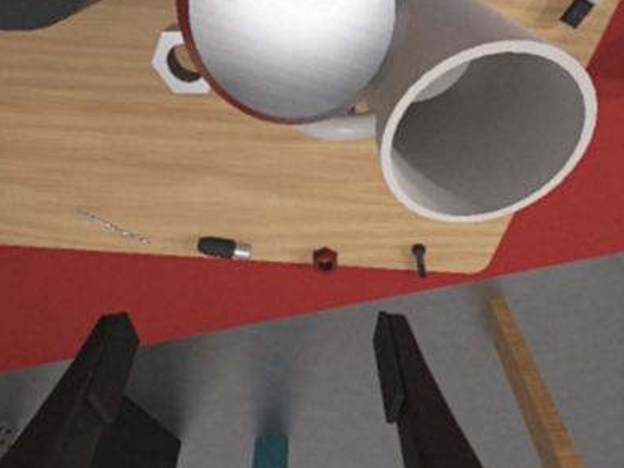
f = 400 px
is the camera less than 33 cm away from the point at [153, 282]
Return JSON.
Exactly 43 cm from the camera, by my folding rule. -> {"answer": false}
